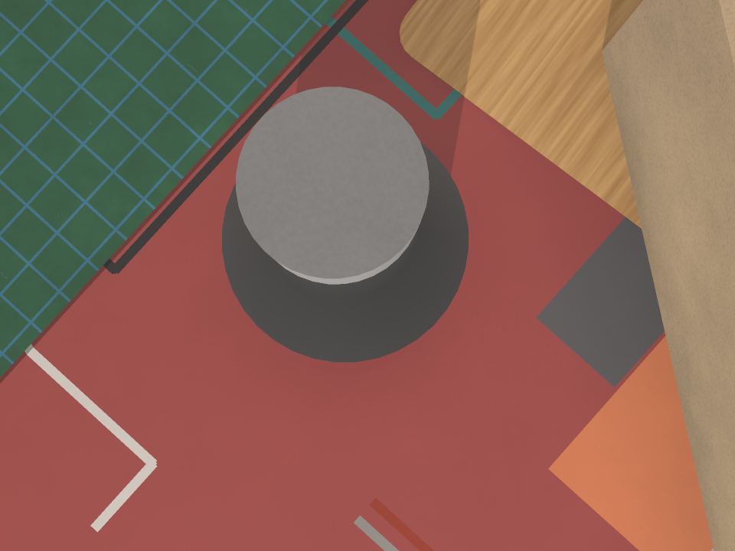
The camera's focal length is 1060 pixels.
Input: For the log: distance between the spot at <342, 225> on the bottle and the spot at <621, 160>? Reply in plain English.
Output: About 25.5 cm apart.
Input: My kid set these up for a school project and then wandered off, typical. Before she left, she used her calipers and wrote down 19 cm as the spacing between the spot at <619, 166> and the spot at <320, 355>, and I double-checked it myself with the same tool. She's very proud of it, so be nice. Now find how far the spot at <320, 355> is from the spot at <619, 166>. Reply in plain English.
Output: It's 19 cm, as stated.
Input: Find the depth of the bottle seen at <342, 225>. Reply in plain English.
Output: Depth: 16.5 cm.
